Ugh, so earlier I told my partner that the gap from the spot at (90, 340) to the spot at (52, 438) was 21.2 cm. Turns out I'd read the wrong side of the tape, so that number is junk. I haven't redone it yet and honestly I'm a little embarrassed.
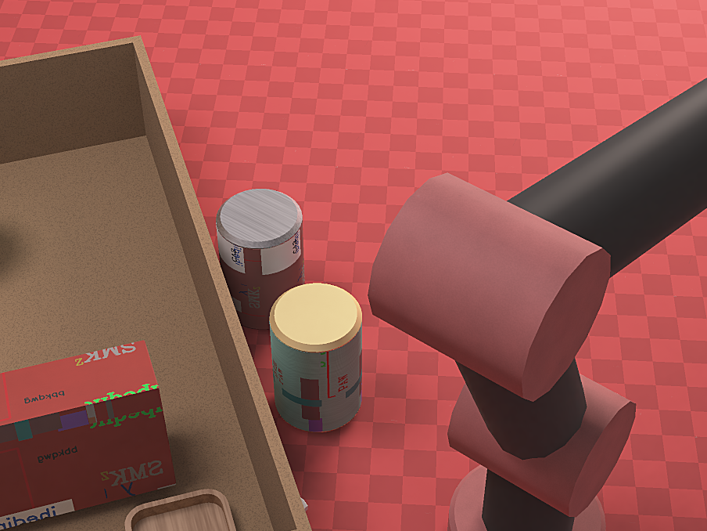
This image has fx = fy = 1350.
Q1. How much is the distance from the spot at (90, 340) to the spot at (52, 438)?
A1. about 19.5 cm

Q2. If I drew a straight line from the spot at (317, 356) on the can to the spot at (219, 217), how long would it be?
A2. about 17.2 cm

